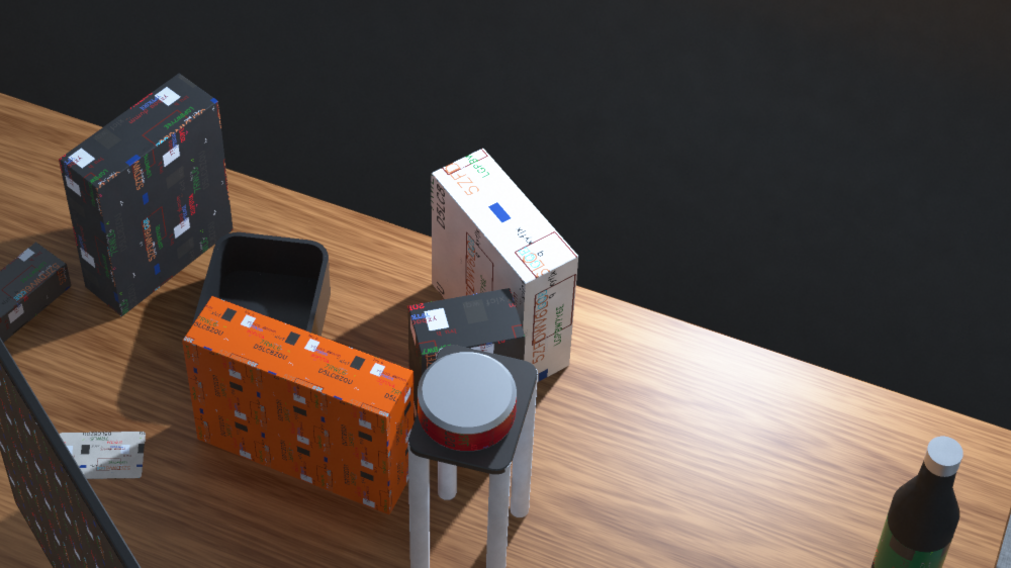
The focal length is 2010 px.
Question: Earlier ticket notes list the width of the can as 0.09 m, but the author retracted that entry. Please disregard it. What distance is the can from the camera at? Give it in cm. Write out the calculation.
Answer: Real size ~ 8.3 cm
Opposite edges: (418, 401), (516, 401)
Size in the image = 516 - 418 = 98 px
Depth = focal length * real size / size in the image = 2010 * 8.3 / 98 = 170.2 cm
